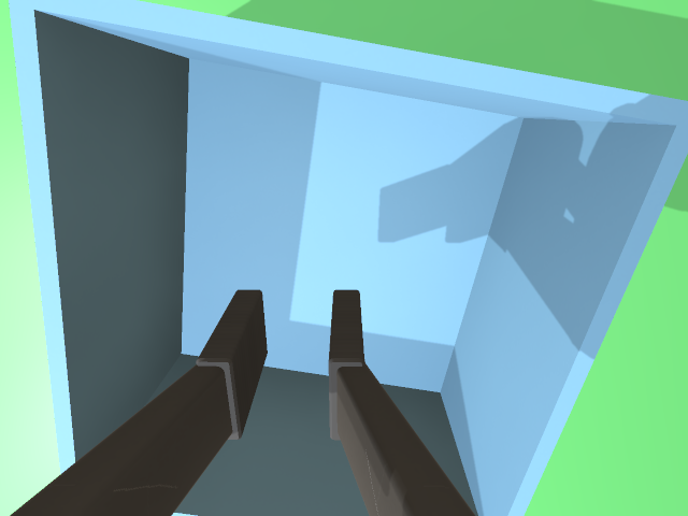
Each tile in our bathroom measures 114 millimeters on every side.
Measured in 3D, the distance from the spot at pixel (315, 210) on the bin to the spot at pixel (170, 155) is 52 millimeters.
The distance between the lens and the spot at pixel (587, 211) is 93 millimeters.
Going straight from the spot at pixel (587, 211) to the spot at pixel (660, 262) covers 93 millimeters.
